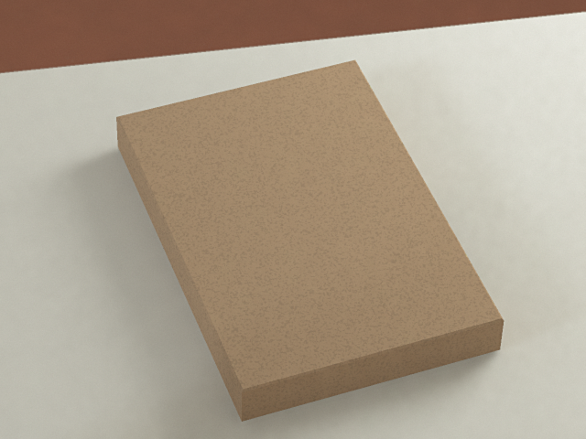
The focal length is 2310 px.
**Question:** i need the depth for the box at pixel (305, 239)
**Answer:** Seen from the camera, the box at pixel (305, 239) lies at a depth of 96.7 centimetres.

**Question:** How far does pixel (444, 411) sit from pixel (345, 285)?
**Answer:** The vector from pixel (345, 285) to pixel (444, 411) has a length of 6.6 centimetres.

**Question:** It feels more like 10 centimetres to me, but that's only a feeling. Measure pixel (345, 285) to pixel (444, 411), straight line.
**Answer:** Measured in 3D, the distance from pixel (345, 285) to pixel (444, 411) is 6.6 centimetres.

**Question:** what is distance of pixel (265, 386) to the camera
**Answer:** The range from the camera to pixel (265, 386) is 91.3 centimetres.

